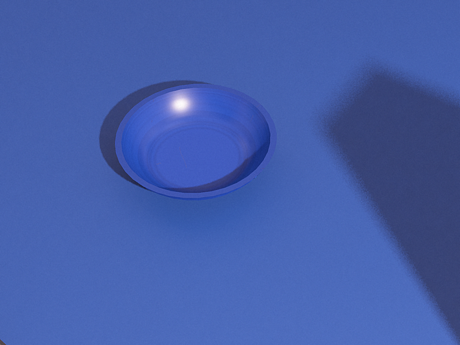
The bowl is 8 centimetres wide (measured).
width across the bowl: 8 centimetres
